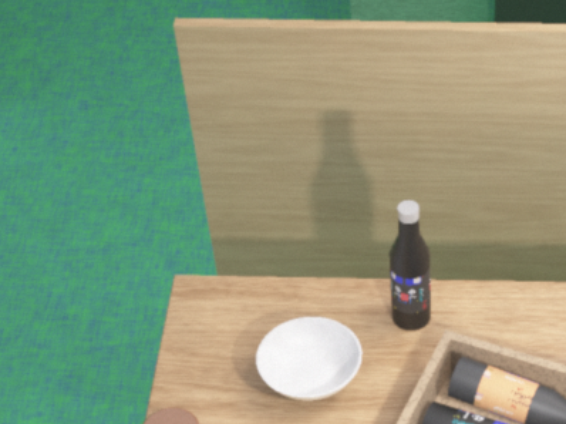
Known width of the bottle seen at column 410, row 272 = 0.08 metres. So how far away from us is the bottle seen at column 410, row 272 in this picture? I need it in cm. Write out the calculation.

Actual span = 8.0 cm (as stated)
Edge pixels: (390, 266), (430, 266)
Span in pixels = 430 - 390 = 40 px
Focal length ≈ 1460 px
Depth = focal length * actual span / span in pixels = 1460 * 8.0 / 40 = 292.0 cm
